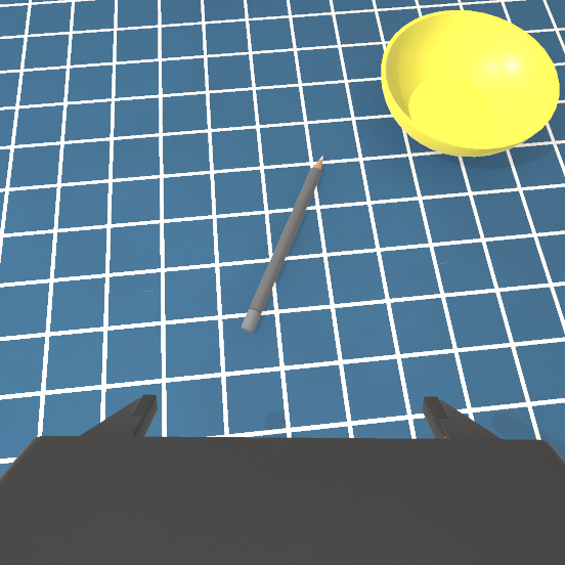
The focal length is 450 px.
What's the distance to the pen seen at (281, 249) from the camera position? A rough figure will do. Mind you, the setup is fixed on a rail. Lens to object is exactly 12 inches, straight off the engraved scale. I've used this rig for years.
12 inches
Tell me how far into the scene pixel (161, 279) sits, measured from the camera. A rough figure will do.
12 inches
